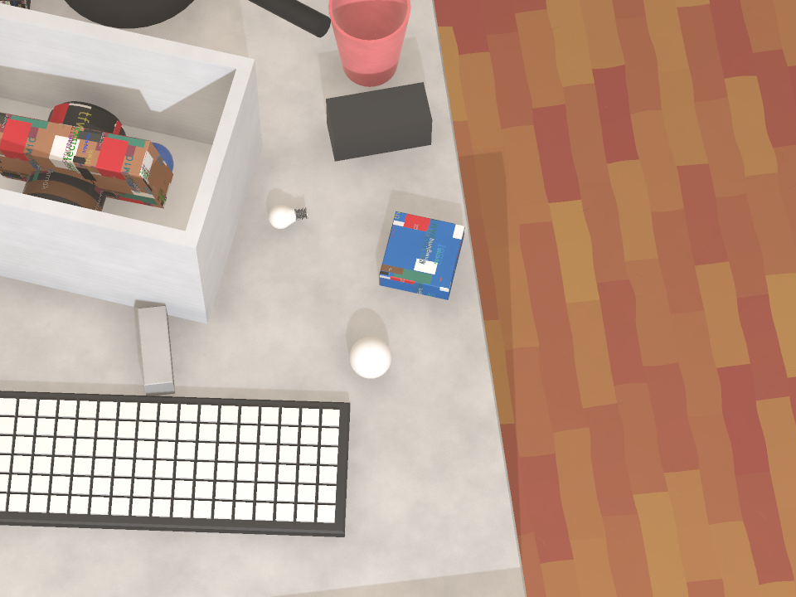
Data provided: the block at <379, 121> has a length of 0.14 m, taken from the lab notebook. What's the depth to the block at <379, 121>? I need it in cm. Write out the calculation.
Physical span = 14.0 cm (as stated)
Edges: (328, 130), (430, 112)
Span in pixels = sqrt((430 - 328)^2 + (130 - 112)^2) = 104 px
Focal length: about 2540 px
Distance = focal length * physical span / span in pixels = 2540 * 14.0 / 104 = 341.9 cm
